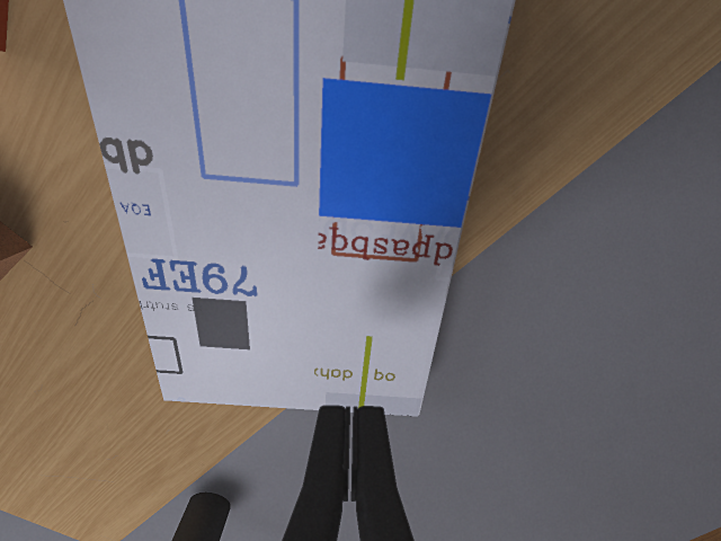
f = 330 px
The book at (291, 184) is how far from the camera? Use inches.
About 4.7 in
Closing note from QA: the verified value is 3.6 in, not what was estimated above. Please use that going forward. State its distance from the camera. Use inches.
3.6 in
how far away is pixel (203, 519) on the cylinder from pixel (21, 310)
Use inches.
About 5.2 in
